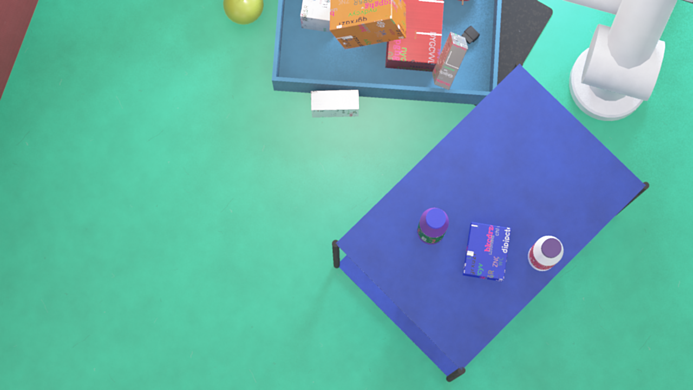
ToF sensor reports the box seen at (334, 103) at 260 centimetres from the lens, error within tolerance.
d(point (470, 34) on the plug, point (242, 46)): 42 centimetres
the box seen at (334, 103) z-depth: 260 centimetres
